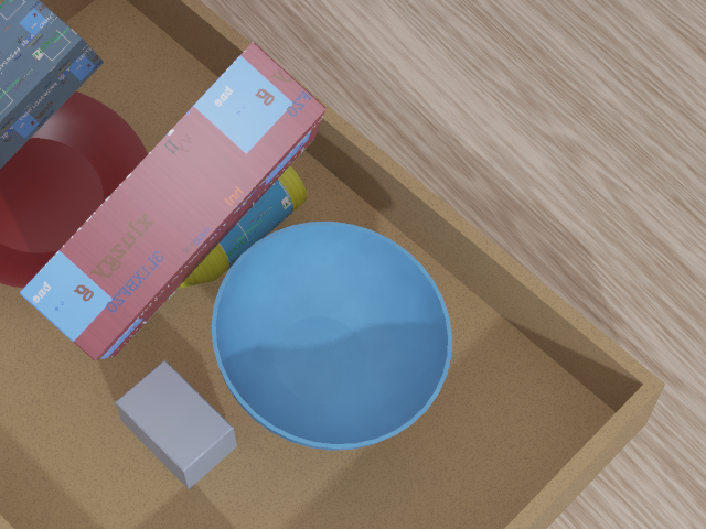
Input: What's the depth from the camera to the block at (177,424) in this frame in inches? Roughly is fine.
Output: 43
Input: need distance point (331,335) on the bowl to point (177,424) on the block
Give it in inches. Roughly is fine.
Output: 5
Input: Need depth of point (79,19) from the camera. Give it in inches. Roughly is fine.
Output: 52
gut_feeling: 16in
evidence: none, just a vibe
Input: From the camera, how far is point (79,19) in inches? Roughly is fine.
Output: 52
